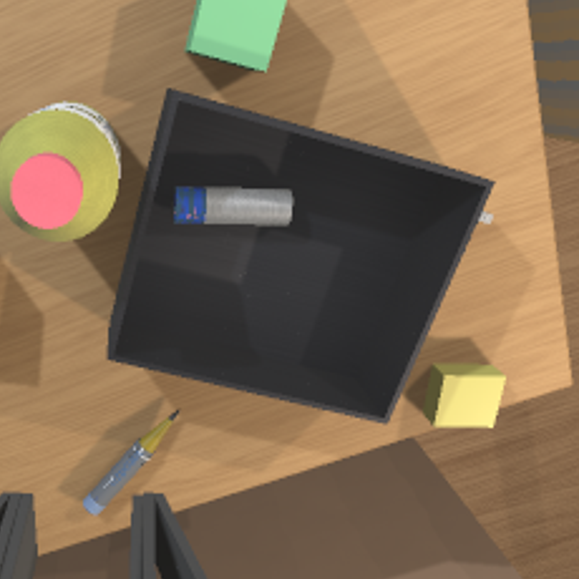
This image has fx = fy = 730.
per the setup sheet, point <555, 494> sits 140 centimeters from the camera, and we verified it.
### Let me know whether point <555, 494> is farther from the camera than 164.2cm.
Nope

